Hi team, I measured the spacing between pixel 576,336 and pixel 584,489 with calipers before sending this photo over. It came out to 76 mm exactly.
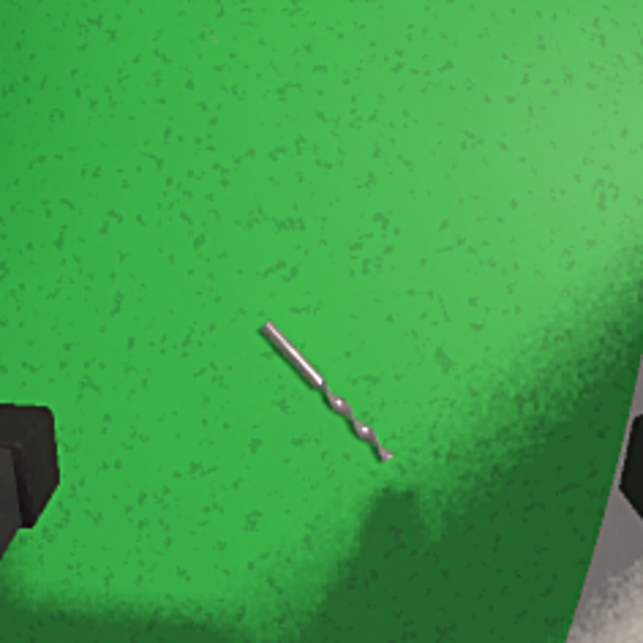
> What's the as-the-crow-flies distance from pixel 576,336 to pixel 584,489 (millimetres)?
76 mm
